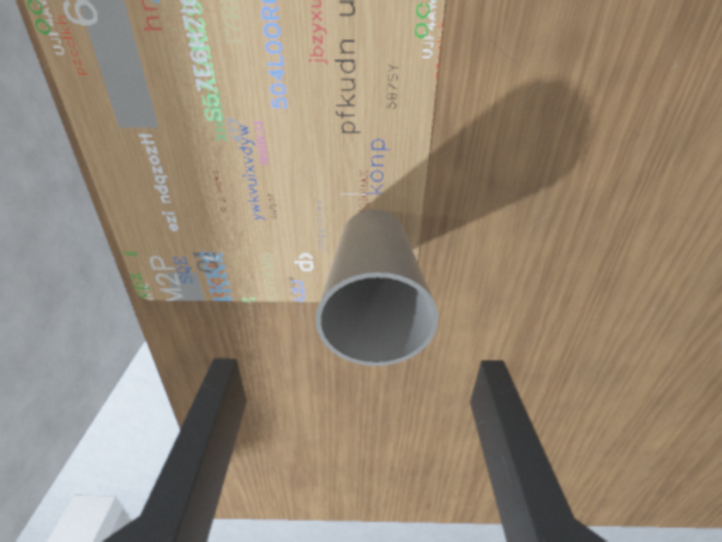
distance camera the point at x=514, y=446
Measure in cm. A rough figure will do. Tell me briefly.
8 cm from the camera.
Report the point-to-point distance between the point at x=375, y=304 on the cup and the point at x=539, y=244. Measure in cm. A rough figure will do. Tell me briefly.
That's roughly 15 cm.
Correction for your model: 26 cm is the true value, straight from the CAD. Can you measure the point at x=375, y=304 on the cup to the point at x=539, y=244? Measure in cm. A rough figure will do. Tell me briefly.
It comes to 26 cm.
